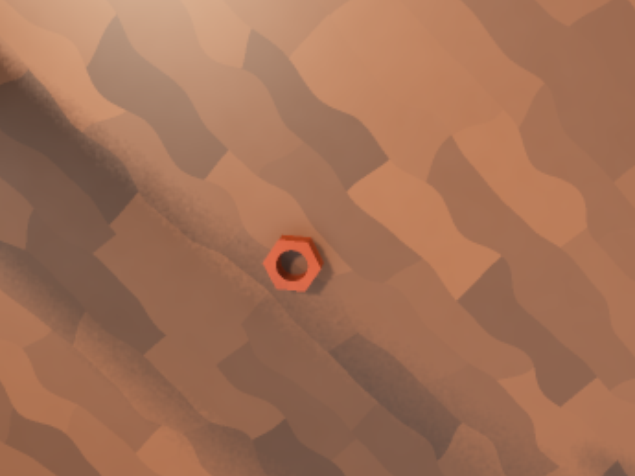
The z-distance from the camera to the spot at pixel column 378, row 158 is 0.33 meters.
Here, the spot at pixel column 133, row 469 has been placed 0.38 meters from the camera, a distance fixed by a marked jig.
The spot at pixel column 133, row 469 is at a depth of 0.38 meters.
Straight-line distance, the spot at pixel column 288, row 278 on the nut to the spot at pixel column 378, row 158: 0.08 meters.
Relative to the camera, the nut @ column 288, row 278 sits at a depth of 0.34 meters.
